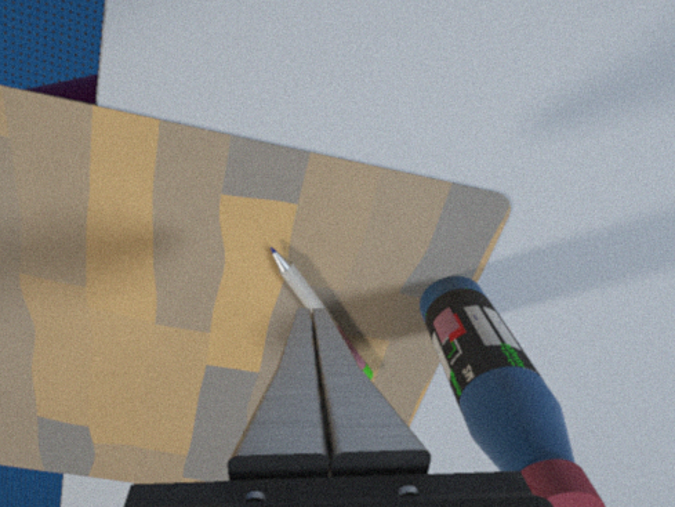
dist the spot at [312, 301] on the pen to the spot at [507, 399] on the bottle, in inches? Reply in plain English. Close to 4.9 inches.
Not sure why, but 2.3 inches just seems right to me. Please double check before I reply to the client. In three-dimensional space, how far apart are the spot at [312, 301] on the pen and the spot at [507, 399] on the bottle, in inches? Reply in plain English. 4.9 inches or so.
